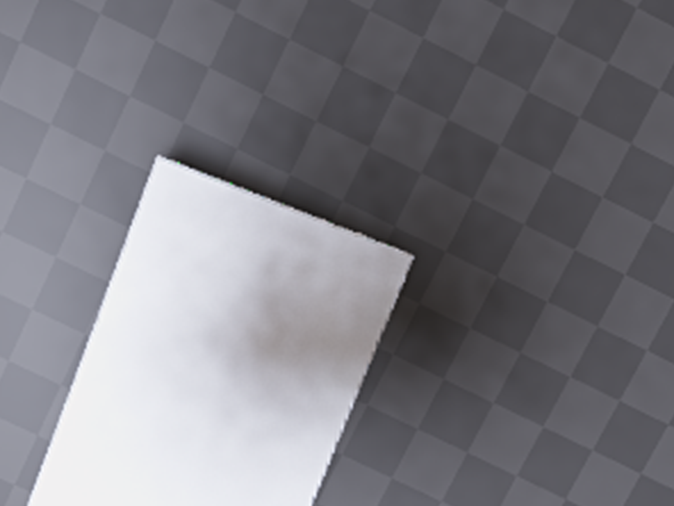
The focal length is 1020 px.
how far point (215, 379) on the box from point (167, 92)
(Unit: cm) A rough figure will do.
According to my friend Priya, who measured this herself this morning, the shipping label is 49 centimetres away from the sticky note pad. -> 8
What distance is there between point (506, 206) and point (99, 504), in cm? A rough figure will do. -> 14
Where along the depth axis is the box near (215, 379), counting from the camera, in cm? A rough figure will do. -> 26
